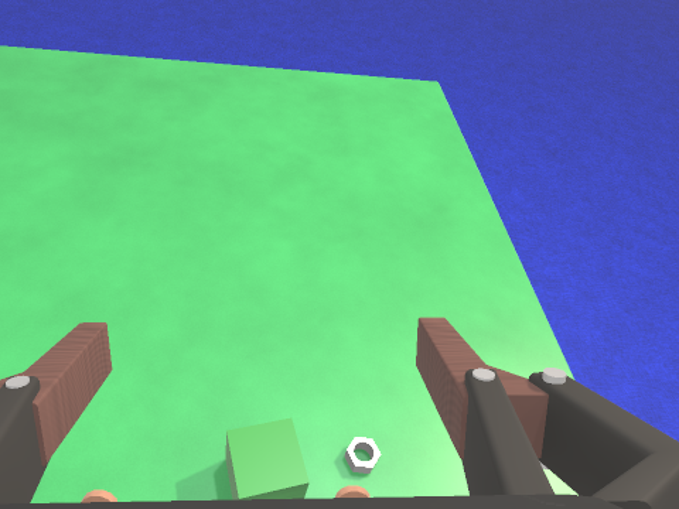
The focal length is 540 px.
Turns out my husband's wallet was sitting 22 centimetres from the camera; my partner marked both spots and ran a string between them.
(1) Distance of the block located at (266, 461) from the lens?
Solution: Approx. 20.1 centimetres
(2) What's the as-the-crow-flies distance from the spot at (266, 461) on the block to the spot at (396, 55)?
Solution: Approx. 234.9 centimetres
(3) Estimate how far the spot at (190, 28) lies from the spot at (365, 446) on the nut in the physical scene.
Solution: Approx. 233.3 centimetres
